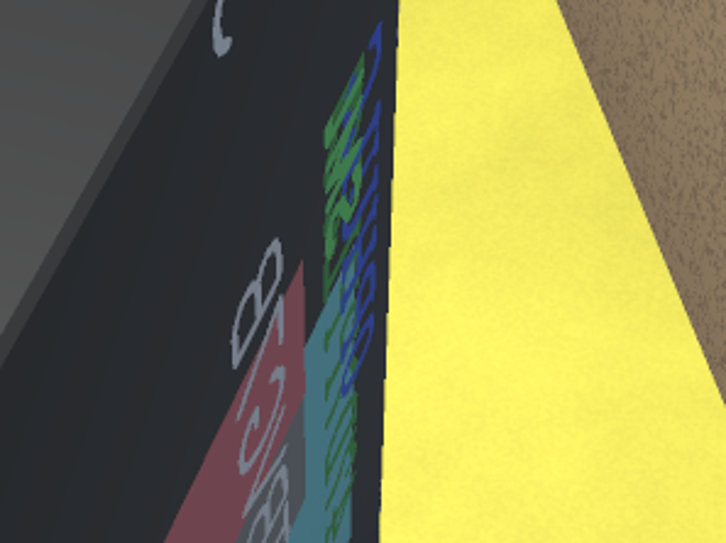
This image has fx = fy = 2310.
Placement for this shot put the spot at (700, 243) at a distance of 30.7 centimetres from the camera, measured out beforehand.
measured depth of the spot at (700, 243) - 30.7 centimetres.
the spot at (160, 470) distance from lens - 17.9 centimetres.
